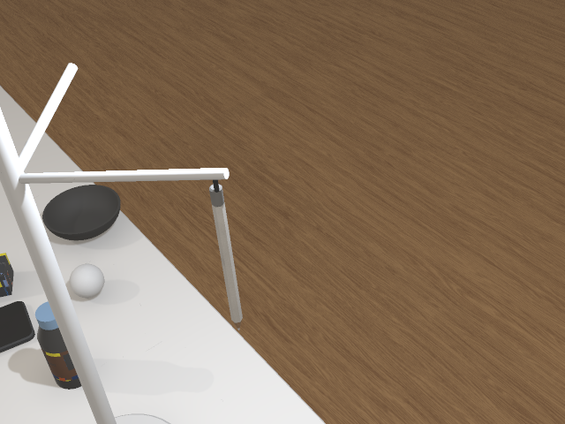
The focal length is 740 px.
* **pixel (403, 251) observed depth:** 197.6 cm.
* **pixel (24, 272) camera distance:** 97.7 cm.
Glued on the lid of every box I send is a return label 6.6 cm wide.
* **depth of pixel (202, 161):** 236.3 cm.
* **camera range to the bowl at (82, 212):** 106 cm.
